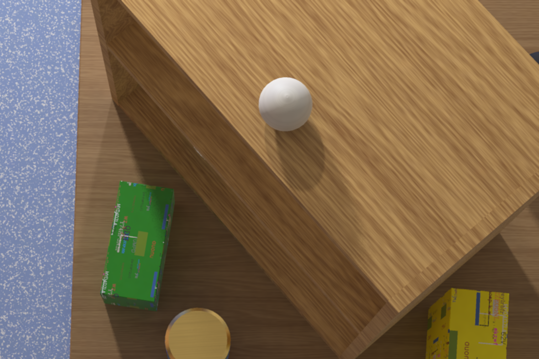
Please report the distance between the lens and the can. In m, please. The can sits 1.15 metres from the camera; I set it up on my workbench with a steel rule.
1.15 metres.

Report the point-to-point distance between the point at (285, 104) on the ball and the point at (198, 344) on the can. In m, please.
0.32 metres.

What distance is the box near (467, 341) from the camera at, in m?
1.12 metres.

